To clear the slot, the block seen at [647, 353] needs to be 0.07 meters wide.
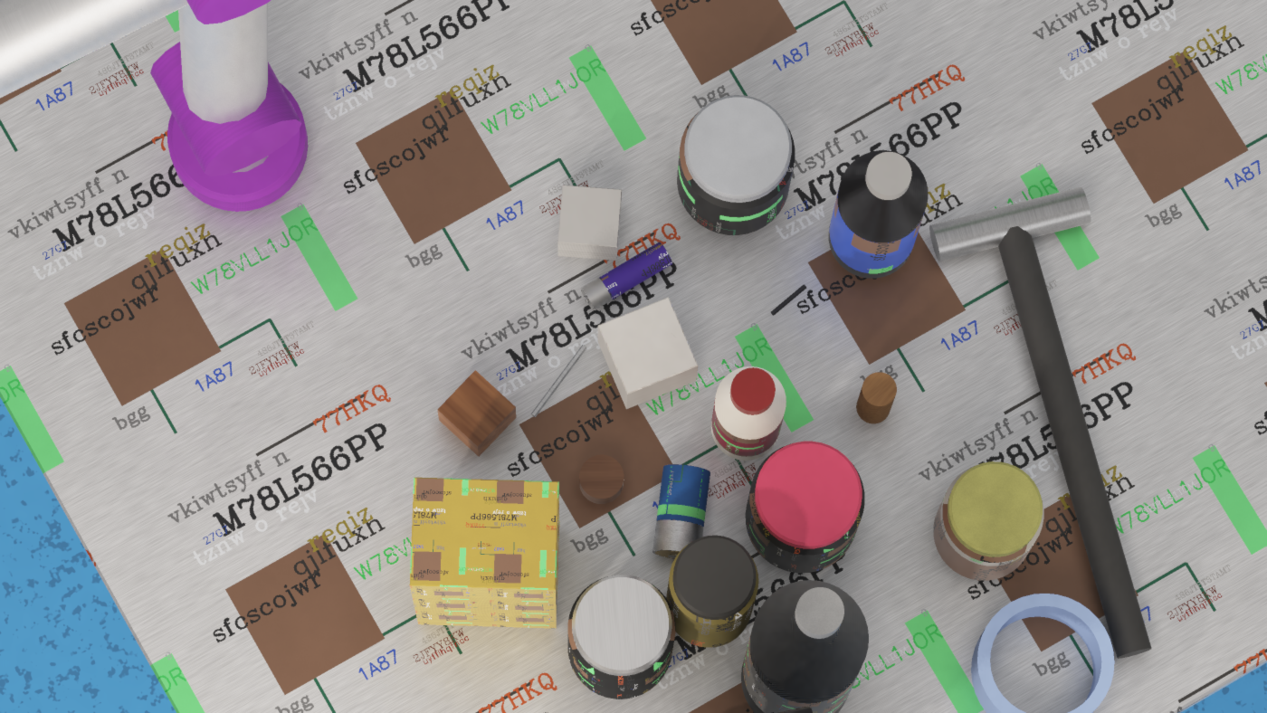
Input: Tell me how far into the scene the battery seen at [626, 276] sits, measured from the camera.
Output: ~3.09 meters.
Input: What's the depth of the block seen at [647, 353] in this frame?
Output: ~3.04 meters.
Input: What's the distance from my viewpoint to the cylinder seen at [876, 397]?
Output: ~3.03 meters.
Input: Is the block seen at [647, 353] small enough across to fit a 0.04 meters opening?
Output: No.
